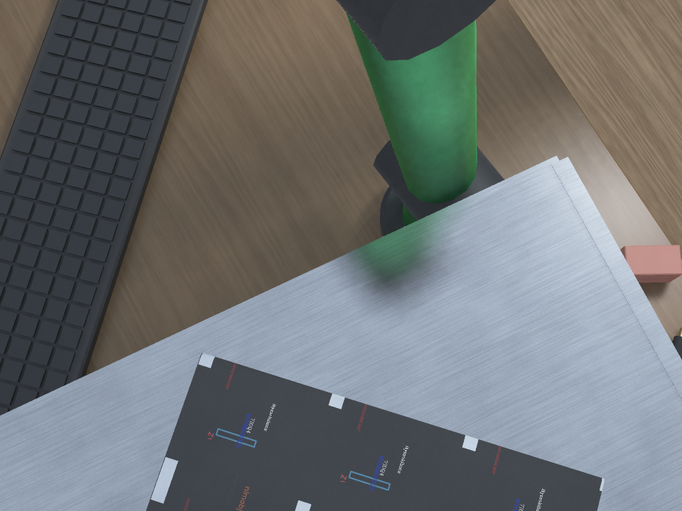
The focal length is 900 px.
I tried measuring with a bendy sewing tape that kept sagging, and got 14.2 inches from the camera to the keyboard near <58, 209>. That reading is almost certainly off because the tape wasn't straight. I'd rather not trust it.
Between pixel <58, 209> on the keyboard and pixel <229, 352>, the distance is 13.8 inches.
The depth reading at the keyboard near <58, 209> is 30.6 inches.
